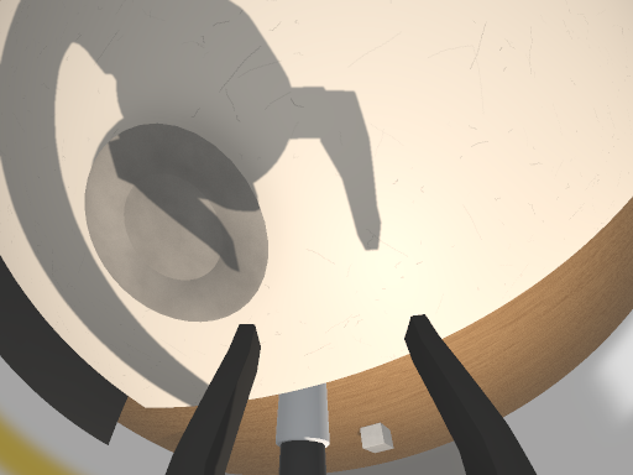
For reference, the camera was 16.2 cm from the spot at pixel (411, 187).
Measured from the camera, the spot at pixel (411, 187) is 16.2 cm away.
